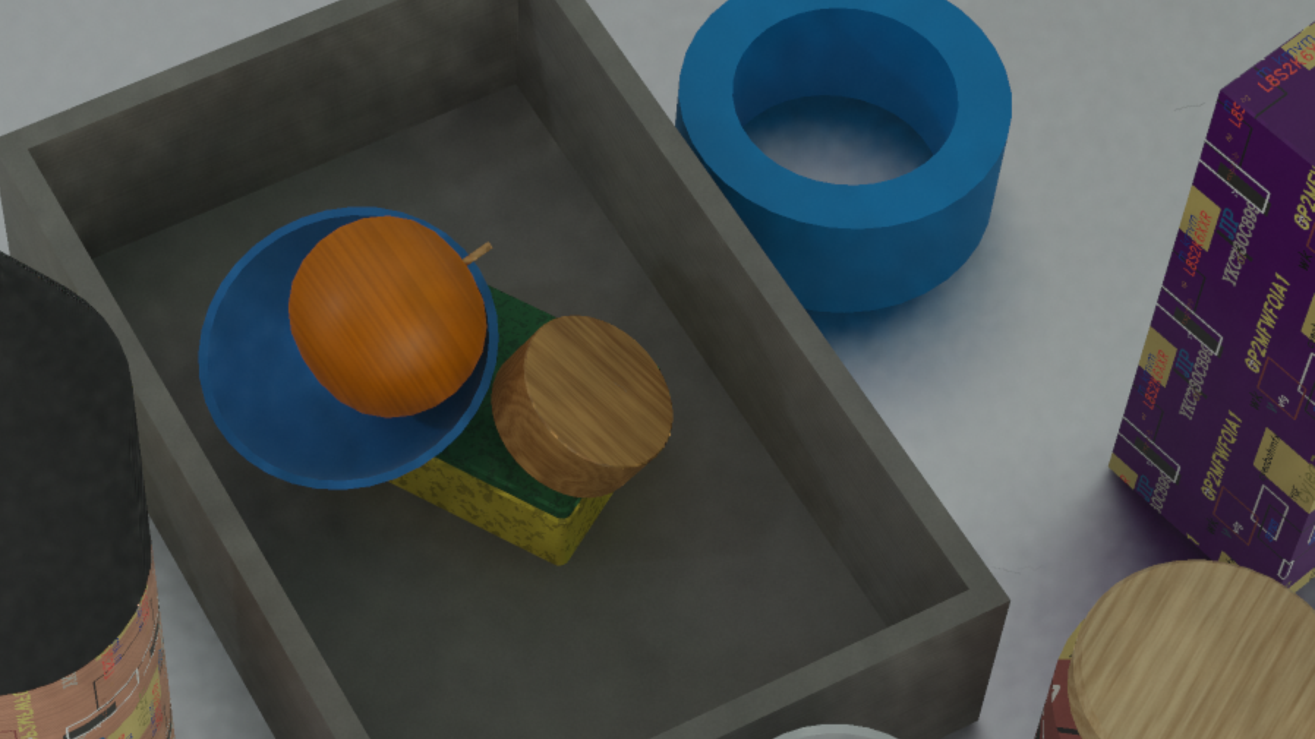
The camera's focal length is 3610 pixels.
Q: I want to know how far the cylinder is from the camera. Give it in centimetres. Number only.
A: 112.1
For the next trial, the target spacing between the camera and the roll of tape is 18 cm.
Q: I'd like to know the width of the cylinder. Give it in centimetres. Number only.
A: 5.3
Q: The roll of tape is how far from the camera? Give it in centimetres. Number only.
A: 125.8
